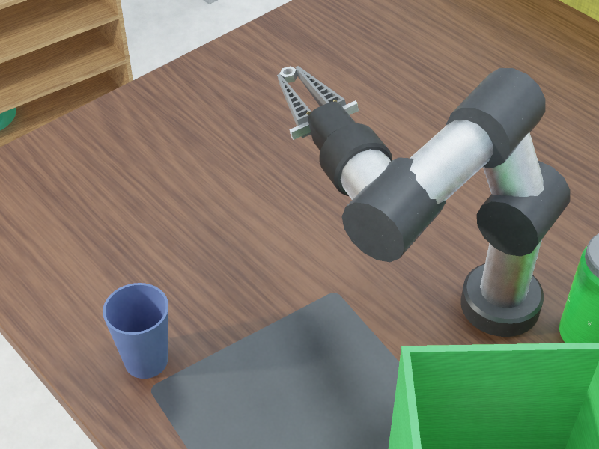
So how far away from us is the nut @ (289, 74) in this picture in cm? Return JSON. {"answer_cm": 120.3}
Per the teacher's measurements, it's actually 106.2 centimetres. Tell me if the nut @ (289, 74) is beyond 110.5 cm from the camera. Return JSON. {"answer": false}
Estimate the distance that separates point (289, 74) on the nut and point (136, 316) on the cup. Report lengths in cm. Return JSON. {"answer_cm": 31.1}
